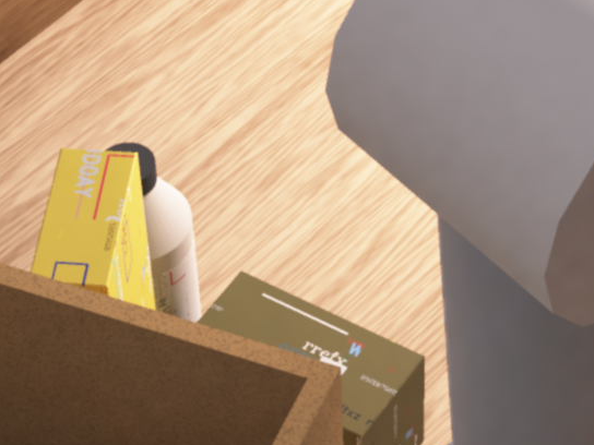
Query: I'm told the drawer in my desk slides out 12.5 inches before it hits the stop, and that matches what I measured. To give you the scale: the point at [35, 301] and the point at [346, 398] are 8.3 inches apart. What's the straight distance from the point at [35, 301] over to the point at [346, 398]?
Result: 8.3 inches
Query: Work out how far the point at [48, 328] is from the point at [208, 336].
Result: approximately 3.4 inches
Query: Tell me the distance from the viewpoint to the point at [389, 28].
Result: approximately 33.3 inches
